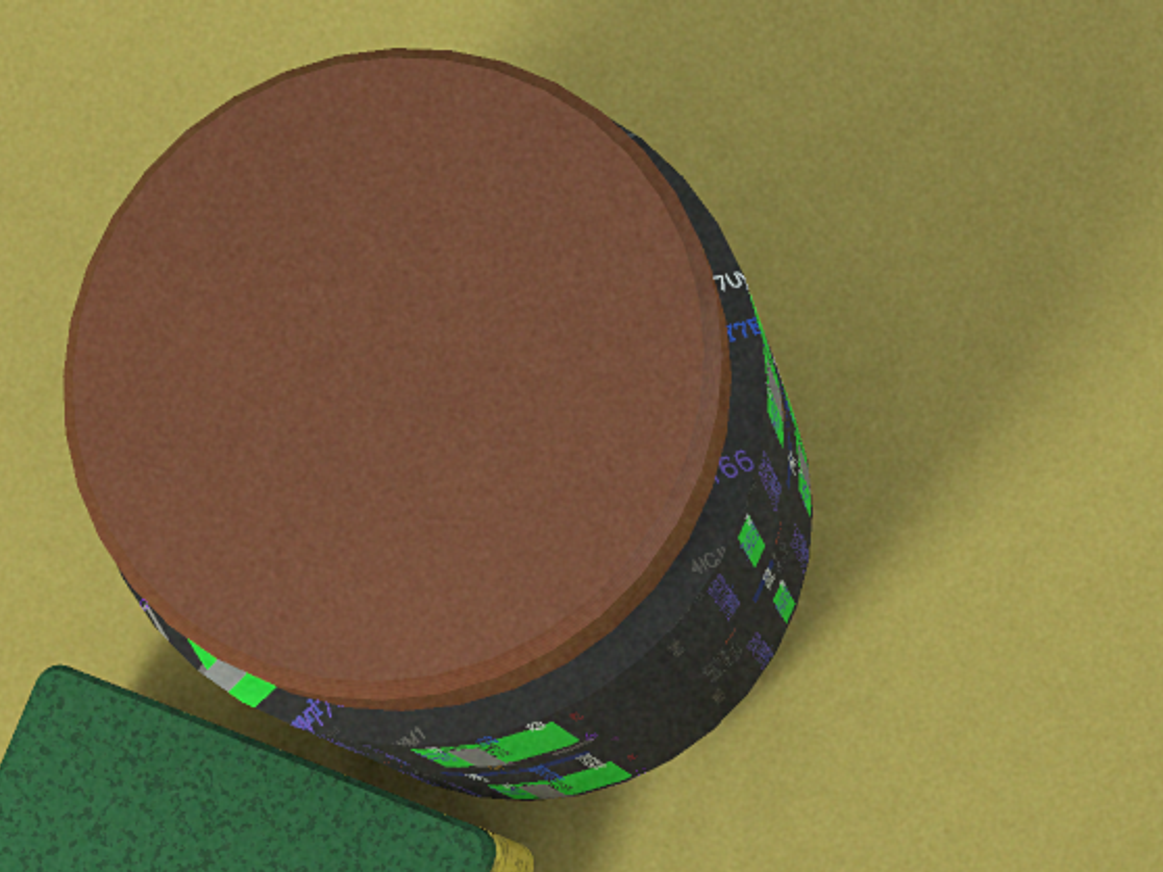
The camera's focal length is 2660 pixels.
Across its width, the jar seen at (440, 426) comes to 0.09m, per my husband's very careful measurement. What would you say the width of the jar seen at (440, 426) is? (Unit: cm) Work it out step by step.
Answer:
Physical size ~ 9.0 cm, as given
So the width is 9.0 cm.
